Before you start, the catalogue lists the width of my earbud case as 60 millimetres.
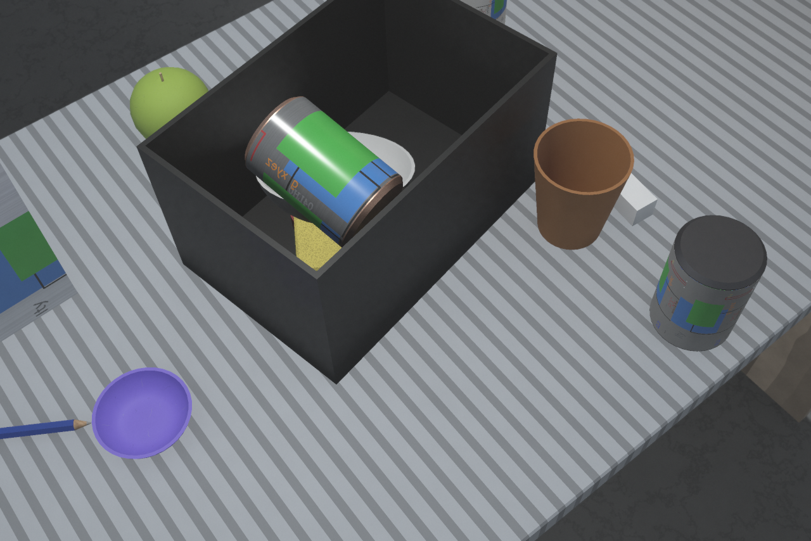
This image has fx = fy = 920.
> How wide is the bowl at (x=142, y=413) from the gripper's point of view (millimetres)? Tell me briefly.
The bowl at (x=142, y=413): about 82 millimetres.
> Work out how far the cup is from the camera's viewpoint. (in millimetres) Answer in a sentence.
The cup sits about 882 millimetres away.
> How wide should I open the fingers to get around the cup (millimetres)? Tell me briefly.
roughly 84 millimetres
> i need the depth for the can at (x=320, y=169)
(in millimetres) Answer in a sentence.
The depth is 704 millimetres.
